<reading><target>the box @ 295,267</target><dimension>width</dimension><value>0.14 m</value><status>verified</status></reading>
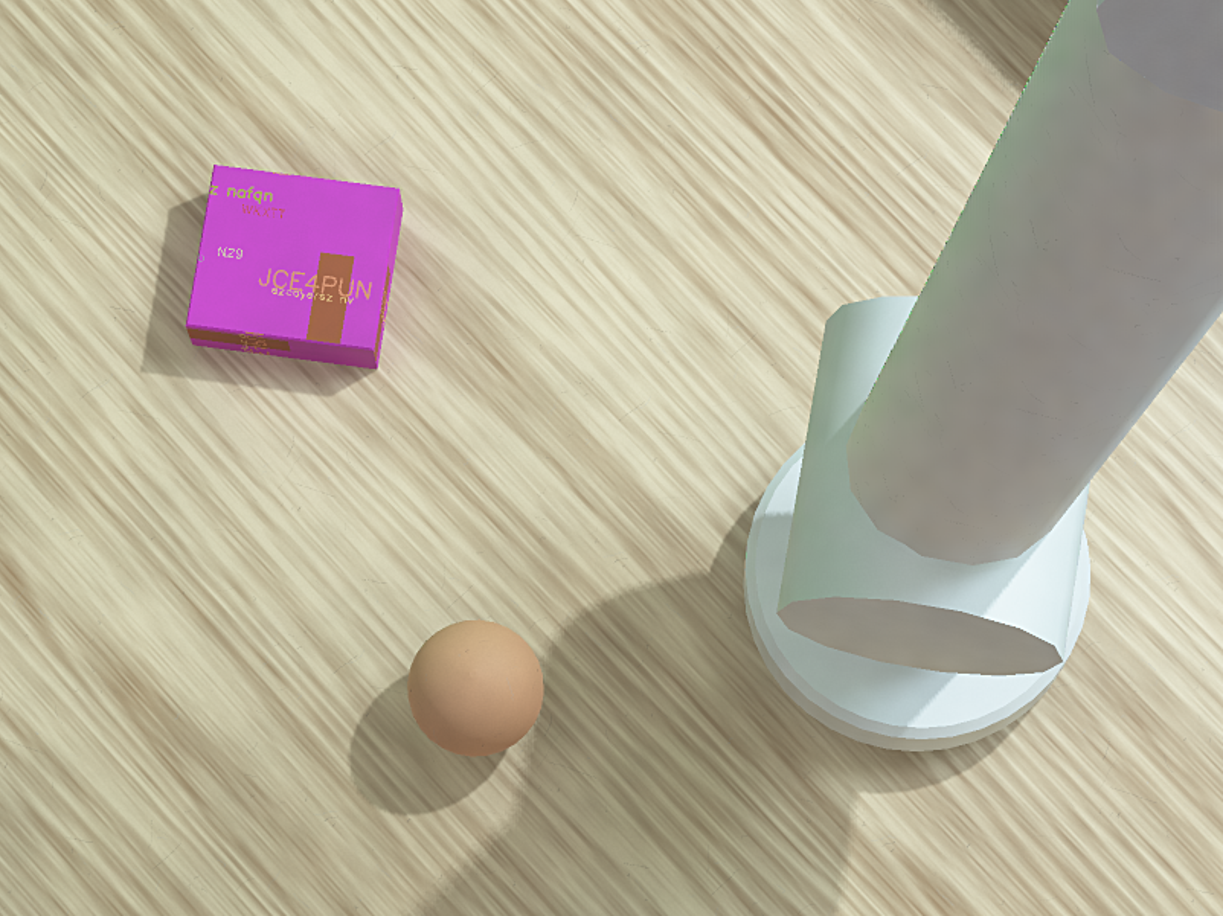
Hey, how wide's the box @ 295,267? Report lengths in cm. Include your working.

True span = 14.0 cm (as stated)
There's nothing to calculate: the width is 14.0 cm.
